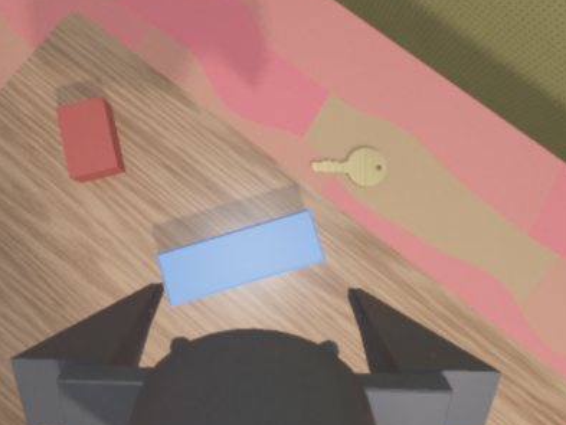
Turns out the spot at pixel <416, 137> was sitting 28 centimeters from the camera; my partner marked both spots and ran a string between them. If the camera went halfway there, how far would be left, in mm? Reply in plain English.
That would be 140 mm.
